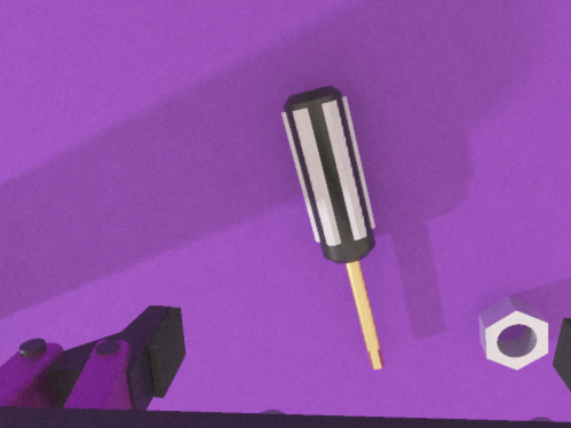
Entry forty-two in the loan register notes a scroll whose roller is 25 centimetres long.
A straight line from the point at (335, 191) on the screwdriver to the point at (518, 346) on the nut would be 11.1 centimetres long.
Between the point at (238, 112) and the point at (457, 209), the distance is 9.8 centimetres.
